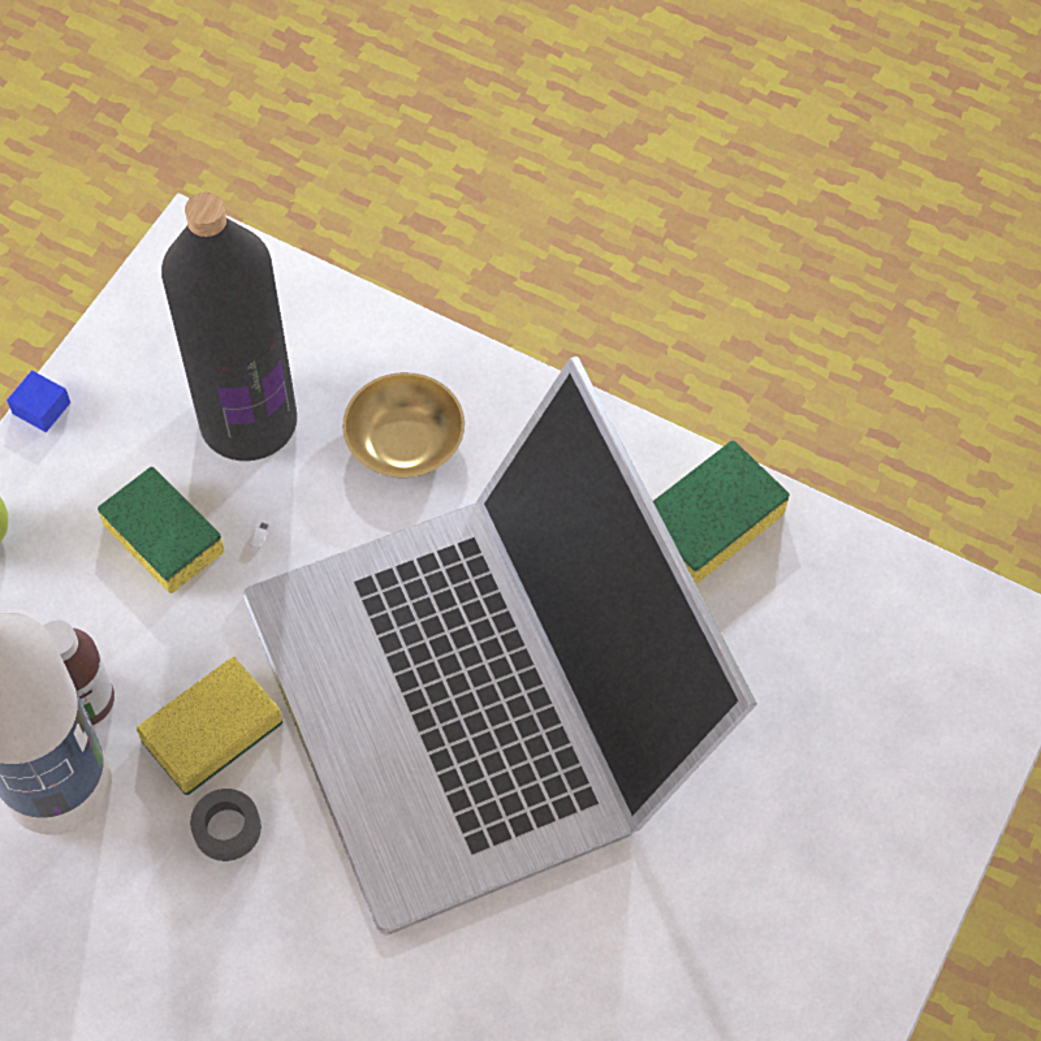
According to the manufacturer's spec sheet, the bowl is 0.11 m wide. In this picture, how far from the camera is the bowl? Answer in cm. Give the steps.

Physical span = 11.0 cm (from the question)
Opposite edges: (342, 425), (463, 425)
Span in the image = 463 - 342 = 121 px
Focal length ≈ 2070 px
Distance from the camera = focal length * physical span / span in the image = 2070 * 11.0 / 121 = 188.2 cm
